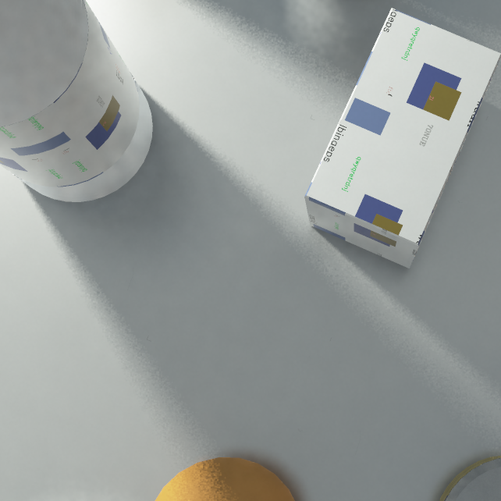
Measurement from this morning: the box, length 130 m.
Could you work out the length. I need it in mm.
Roughly 128 millimeters. The 130 m figure must have the wrong number or unit.
